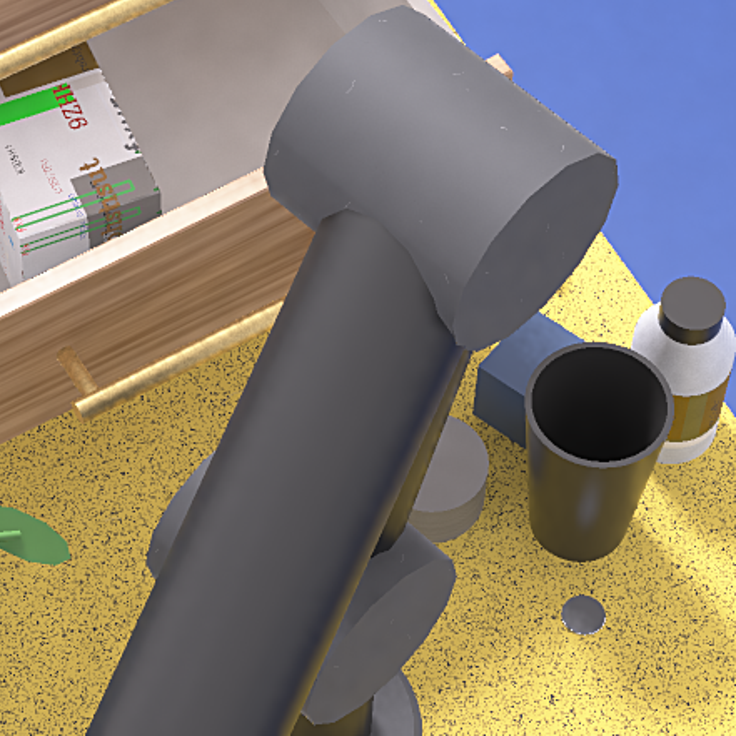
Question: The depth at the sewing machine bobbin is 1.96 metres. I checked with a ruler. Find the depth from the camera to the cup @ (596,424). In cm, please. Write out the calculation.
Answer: True size ≈ 6.2 cm
Opposite edges: (526, 452), (660, 452)
Size in pixels = 660 − 526 = 134 px
Focal length ≈ 2890 px
Depth = focal length × true size ÷ size in pixels = 2890 × 6.2 ÷ 134 = 133.7 cm
